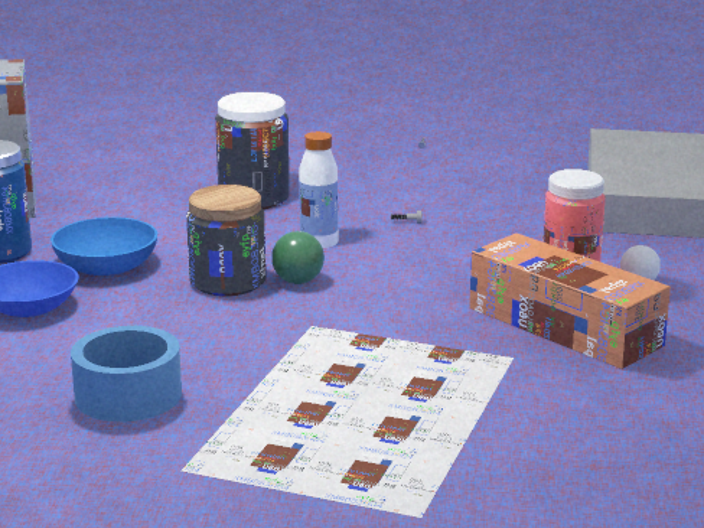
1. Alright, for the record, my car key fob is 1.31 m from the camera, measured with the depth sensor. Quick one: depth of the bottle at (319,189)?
1.63 m
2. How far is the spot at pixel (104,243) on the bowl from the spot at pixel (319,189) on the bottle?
0.25 m
